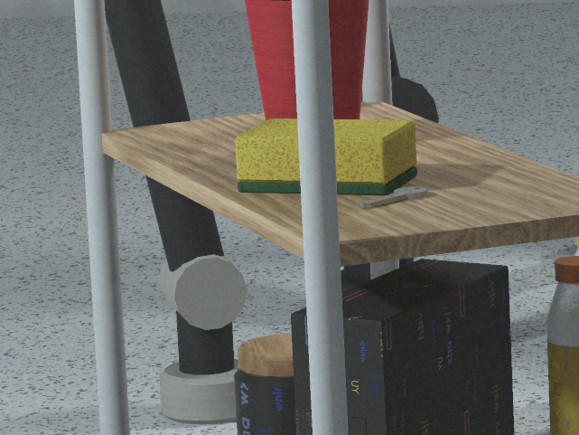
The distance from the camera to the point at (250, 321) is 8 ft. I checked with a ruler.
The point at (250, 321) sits 8 ft from the camera.
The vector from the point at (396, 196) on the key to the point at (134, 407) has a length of 2 ft.
